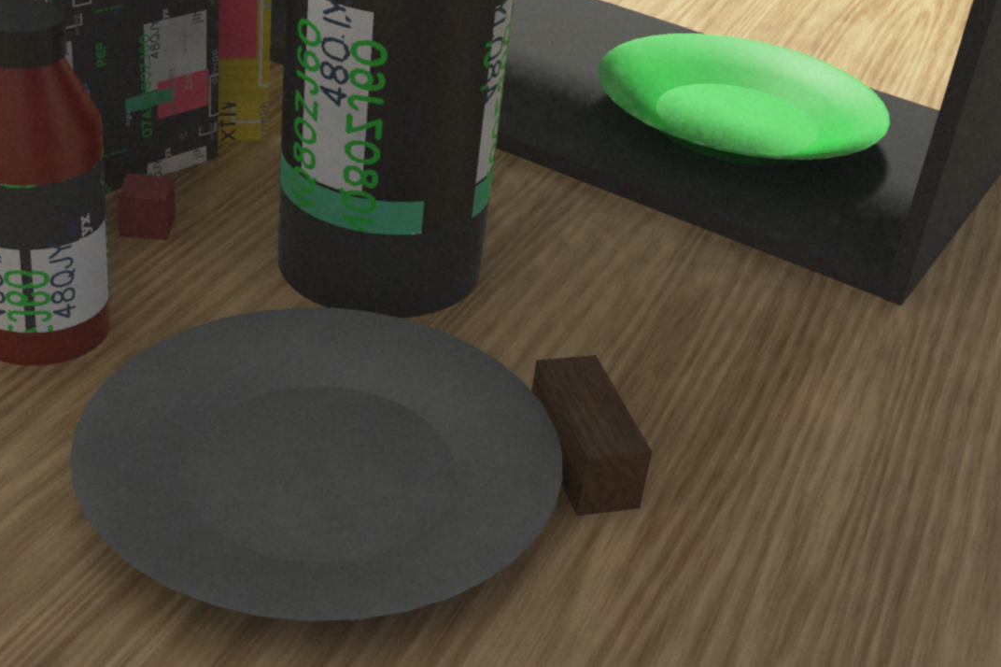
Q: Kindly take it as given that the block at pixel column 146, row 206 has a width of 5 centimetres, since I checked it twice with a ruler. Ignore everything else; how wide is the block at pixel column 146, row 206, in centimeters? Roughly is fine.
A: 5
